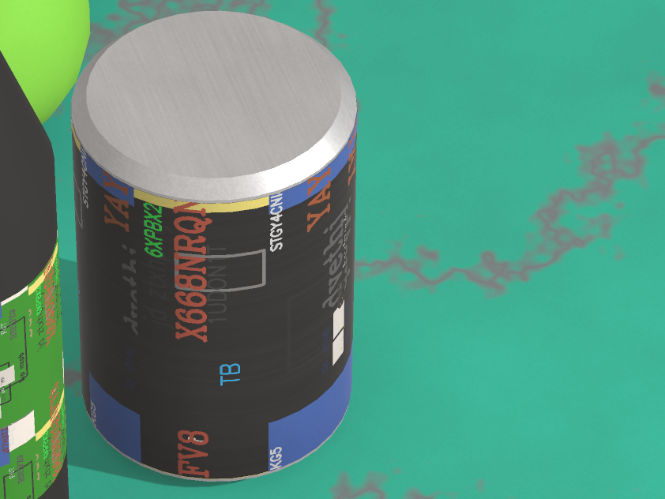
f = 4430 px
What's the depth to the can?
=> approx. 113 cm
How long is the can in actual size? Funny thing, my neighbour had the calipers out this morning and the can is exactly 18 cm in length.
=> 18 cm
